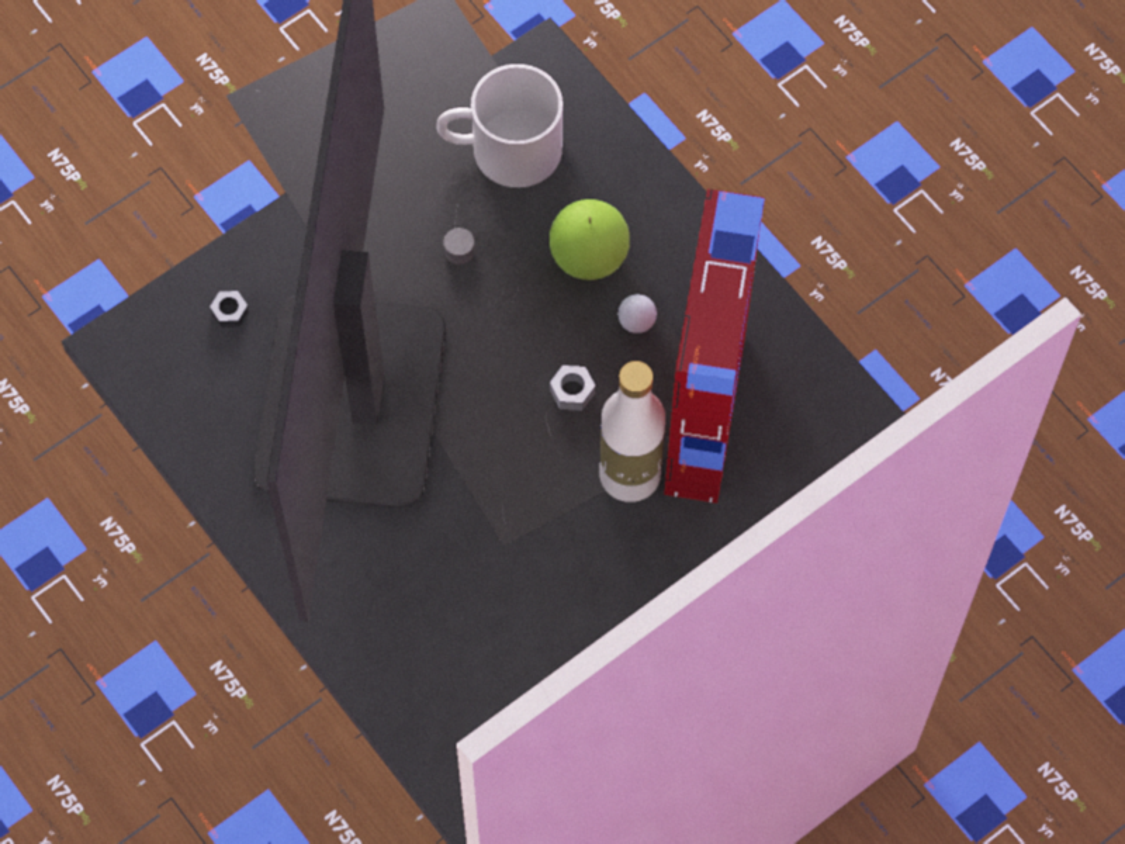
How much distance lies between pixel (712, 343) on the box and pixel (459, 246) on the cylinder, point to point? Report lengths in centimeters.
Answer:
Around 43 centimeters.
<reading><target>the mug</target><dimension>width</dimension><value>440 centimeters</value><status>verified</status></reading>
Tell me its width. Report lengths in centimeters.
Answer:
I think there's been a mix-up: it looks like 11 centimeters, not 440 centimeters.
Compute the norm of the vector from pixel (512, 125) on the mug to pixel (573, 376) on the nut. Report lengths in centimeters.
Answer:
Around 30 centimeters.
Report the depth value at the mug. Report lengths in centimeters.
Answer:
Around 302 centimeters.
